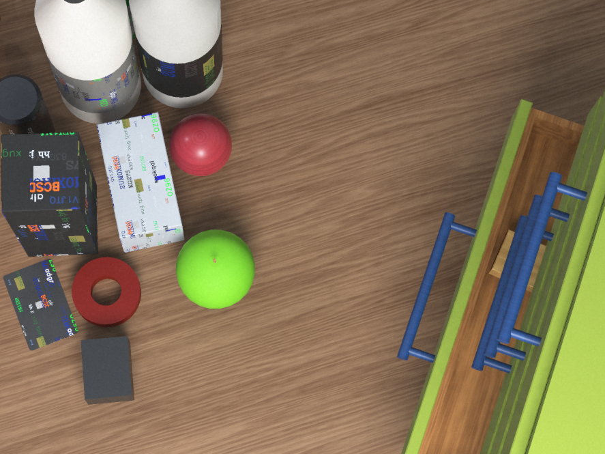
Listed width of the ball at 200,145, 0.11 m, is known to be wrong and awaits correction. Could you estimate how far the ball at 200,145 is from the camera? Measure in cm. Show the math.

Actual size ≈ 6.5 cm
Edges: (169, 144), (231, 144)
Size in the image = 231 - 169 = 62 px
Focal length ≈ 1710 px
Depth = focal length × actual size / size in the image = 1710 × 6.5 / 62 = 179.3 cm
